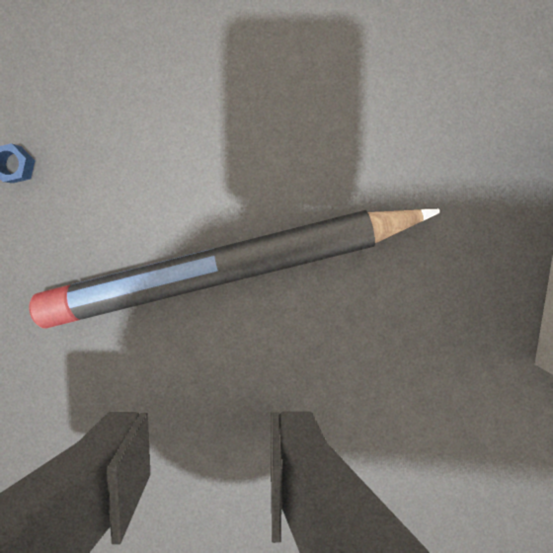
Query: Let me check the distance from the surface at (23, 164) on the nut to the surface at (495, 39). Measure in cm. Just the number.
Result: 13.8
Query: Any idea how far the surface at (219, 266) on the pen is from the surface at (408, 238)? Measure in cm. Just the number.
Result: 5.7
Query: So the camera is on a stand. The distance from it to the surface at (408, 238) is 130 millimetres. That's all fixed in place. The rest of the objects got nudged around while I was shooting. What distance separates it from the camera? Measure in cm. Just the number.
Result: 13
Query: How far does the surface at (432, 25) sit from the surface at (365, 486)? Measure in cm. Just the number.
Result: 12.3
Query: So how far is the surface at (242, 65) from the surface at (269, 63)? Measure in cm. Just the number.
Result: 0.8
